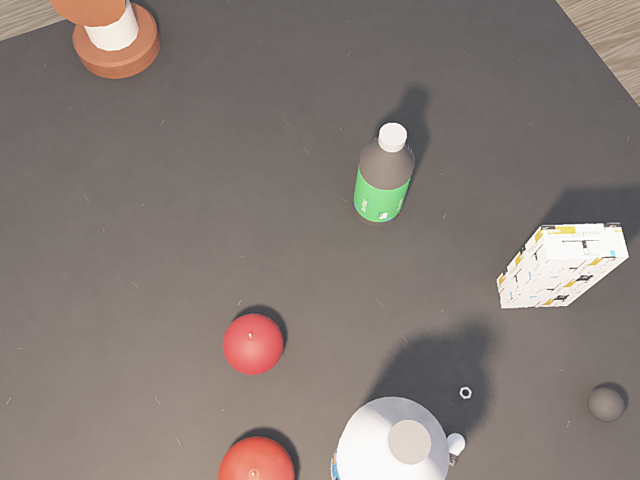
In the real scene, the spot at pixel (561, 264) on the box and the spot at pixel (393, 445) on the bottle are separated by 324 millimetres, point to point.
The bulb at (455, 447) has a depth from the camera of 723 millimetres.
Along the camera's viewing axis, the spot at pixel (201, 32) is 974 millimetres out.
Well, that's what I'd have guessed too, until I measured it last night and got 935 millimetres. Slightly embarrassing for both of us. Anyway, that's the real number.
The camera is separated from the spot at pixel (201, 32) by 935 millimetres.
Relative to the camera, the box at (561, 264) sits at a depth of 642 millimetres.
